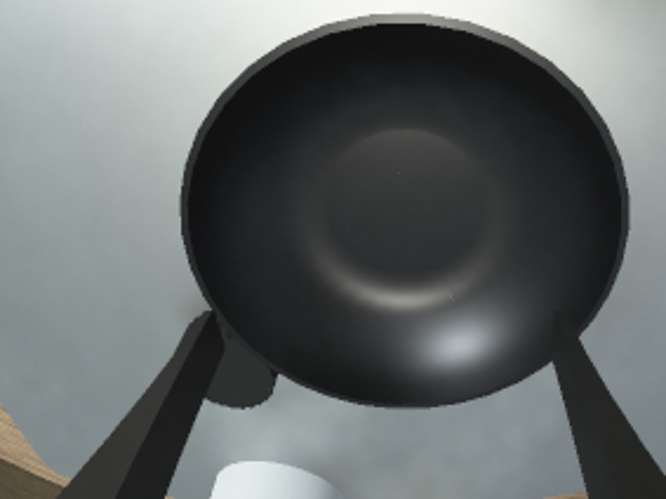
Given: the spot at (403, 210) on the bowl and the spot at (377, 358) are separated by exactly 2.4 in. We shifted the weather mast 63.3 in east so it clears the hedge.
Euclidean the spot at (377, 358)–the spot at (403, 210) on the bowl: 2.4 in
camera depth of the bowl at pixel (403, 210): 7.3 in
